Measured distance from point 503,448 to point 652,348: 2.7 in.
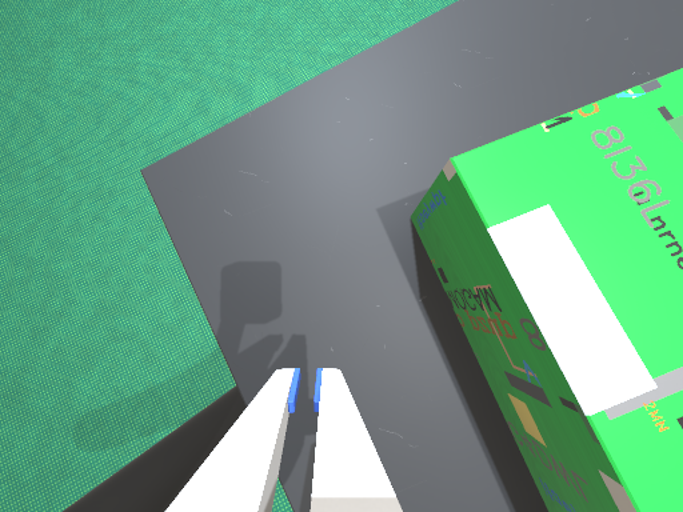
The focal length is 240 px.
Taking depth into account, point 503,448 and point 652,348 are 2.7 in apart.
